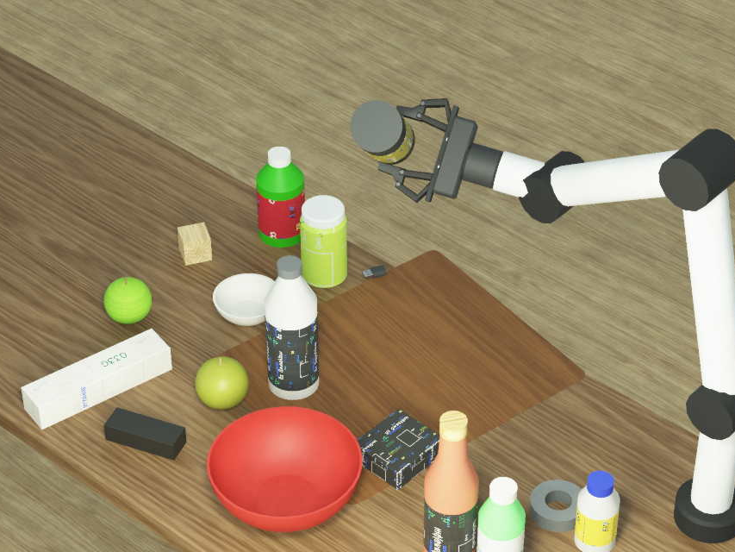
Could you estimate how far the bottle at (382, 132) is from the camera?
Its depth is about 236 cm.

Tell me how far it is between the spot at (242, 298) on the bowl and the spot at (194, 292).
They're about 7 cm apart.

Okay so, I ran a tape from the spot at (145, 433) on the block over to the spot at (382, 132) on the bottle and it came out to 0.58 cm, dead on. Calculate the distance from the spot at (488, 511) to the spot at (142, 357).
approx 54 cm

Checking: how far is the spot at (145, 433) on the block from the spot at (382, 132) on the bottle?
I think there's been a mix-up: it looks like 48 cm, not 0.58 cm.

